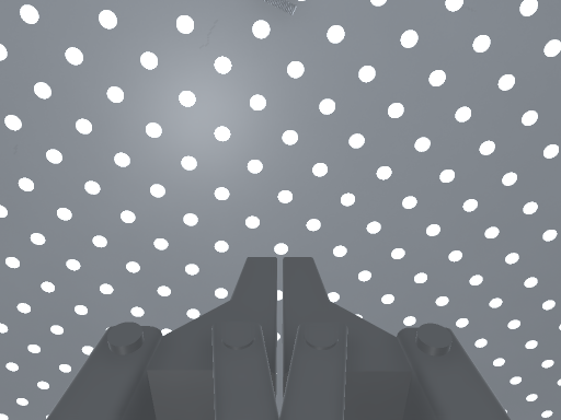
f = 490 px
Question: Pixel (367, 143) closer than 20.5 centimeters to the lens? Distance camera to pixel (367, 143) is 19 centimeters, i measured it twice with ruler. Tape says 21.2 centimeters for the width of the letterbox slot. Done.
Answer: yep

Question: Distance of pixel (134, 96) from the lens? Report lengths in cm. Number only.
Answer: 17.9

